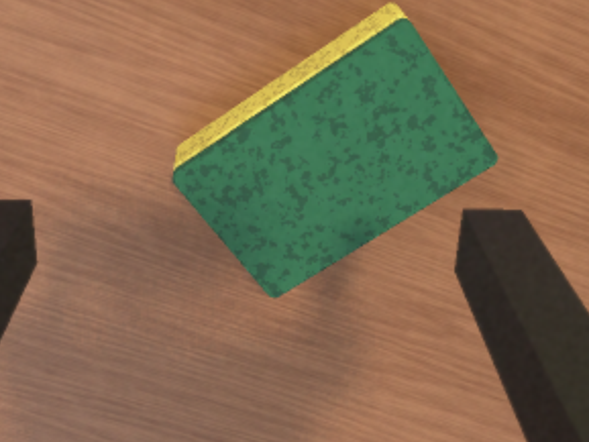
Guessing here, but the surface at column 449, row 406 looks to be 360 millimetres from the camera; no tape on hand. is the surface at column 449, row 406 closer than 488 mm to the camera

yep

